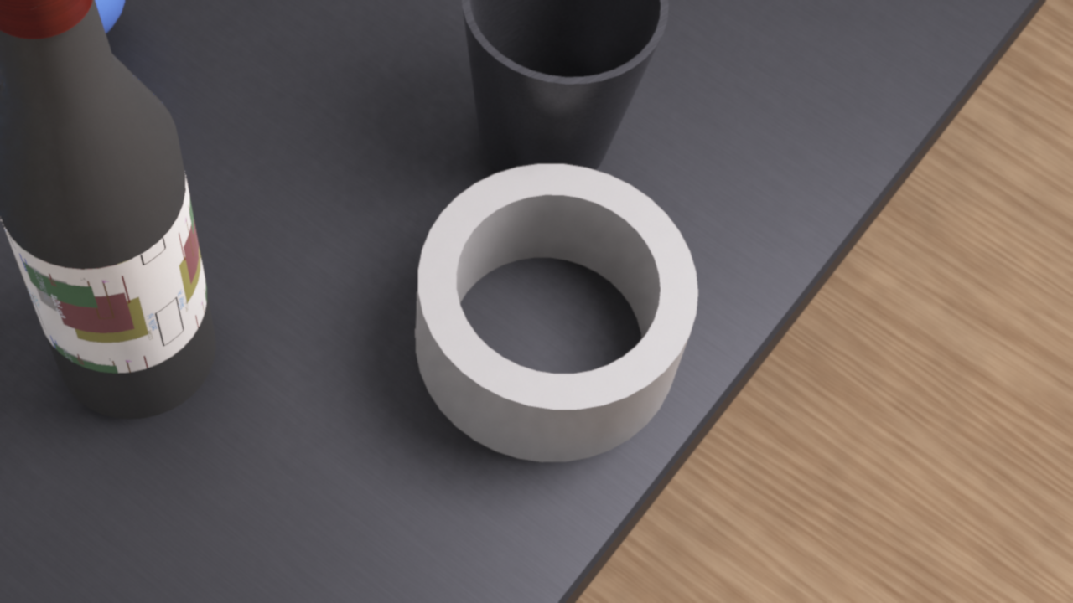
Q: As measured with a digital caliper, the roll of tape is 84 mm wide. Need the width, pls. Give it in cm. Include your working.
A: Physical size ≈ 8.4 cm (from the question)
There's nothing to calculate: the width is 8.4 cm.
